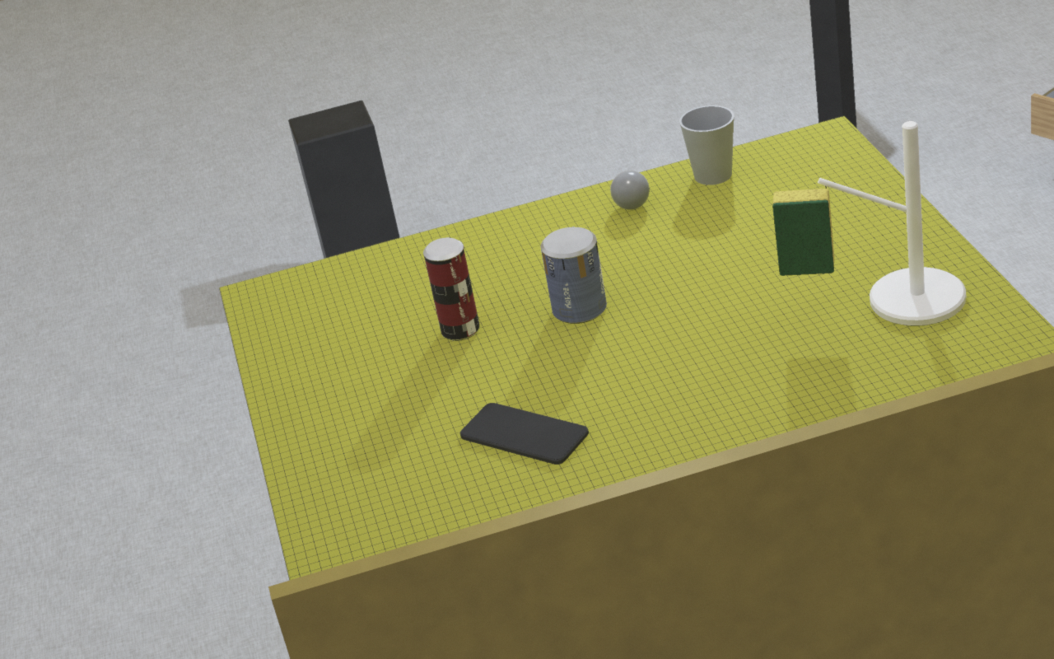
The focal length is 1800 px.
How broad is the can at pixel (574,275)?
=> Approx. 0.07 meters.
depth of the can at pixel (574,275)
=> Approx. 2.34 meters.
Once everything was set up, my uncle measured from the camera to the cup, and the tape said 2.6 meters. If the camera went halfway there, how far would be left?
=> 1.3 meters.
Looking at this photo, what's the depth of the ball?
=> Approx. 2.59 meters.
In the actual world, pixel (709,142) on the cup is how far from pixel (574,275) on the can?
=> Approx. 0.37 meters.
